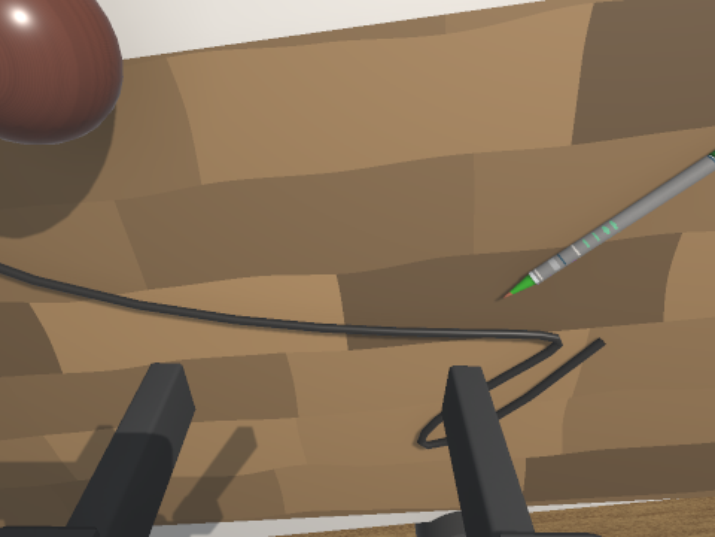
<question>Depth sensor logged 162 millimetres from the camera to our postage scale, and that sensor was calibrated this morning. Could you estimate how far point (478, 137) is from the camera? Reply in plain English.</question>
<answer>208 millimetres or so.</answer>
